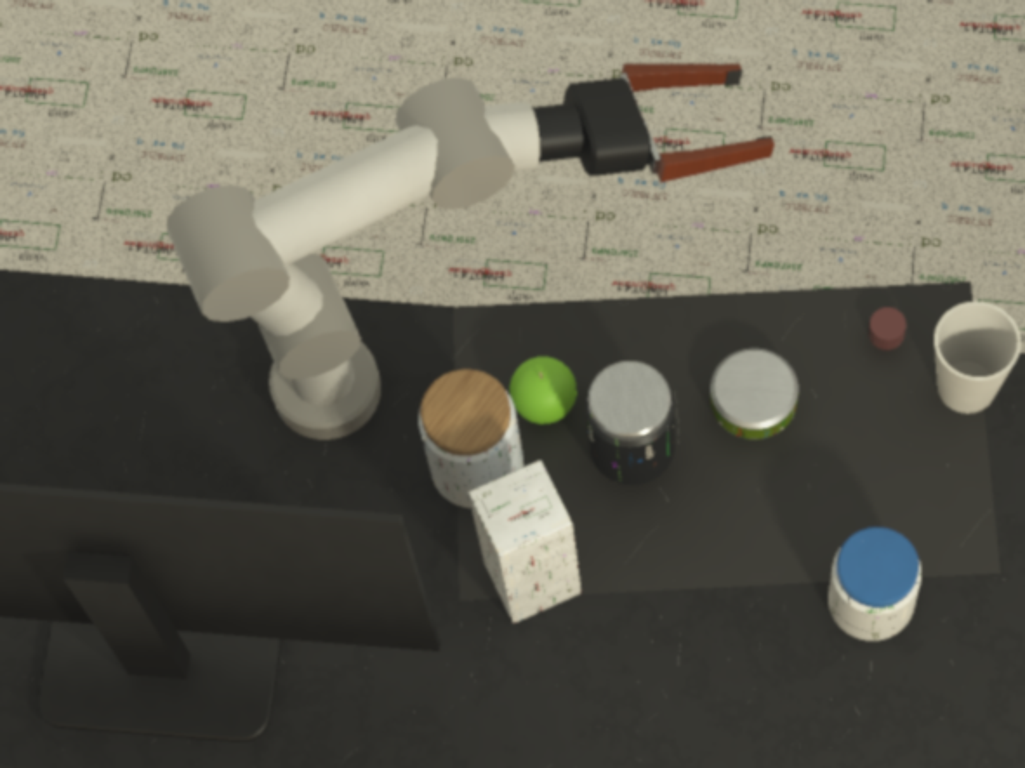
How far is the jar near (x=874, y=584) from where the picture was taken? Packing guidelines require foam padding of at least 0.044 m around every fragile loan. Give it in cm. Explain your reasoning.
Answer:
Real size ≈ 7.9 cm
Edges: (832, 573), (917, 594)
Size in pixels = √((917 - 832)² + (594 - 573)²) = 88 px
Focal length ≈ 2600 px
Distance = focal length × real size / size in pixels = 2600 × 7.9 / 88 = 233.4 cm
